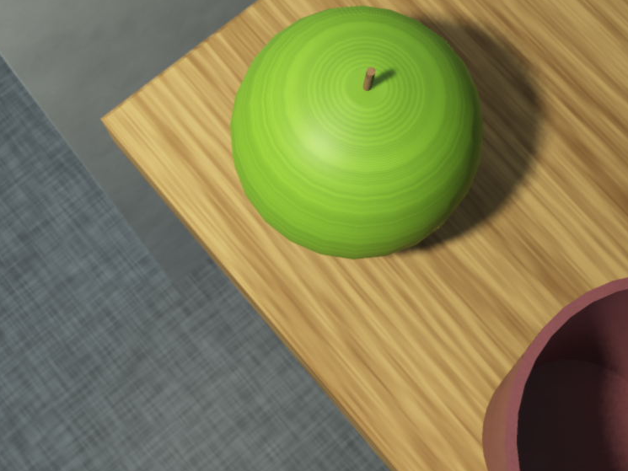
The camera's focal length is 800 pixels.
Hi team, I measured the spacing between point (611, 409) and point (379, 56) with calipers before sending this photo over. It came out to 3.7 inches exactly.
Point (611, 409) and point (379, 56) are 3.7 inches apart.
